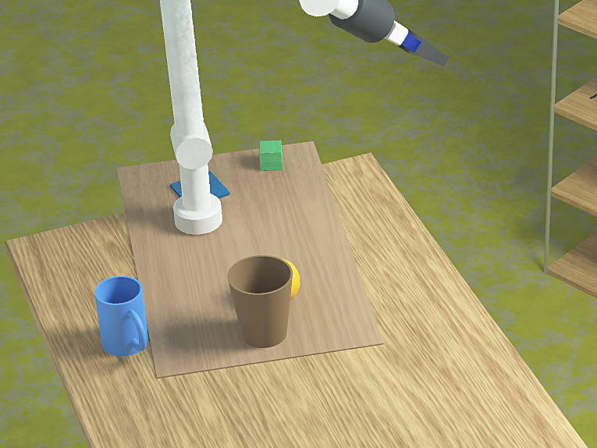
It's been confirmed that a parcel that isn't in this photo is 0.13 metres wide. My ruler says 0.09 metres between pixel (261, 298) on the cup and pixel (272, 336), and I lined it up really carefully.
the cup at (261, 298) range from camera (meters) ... 3.08
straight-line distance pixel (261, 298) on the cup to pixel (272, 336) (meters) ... 0.09
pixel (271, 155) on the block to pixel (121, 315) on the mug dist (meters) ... 0.56
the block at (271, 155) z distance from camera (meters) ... 3.55
